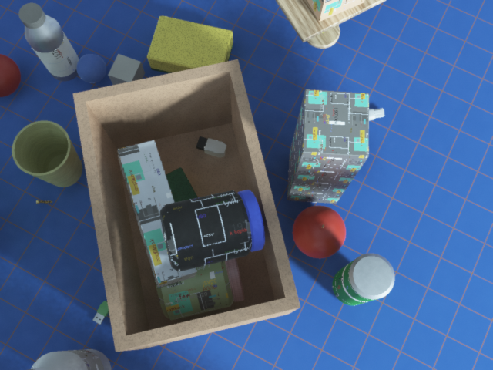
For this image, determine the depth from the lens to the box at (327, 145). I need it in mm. Approx. 601 millimeters.
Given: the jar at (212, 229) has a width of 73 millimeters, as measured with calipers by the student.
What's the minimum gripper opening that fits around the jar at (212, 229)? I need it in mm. 73 millimeters.
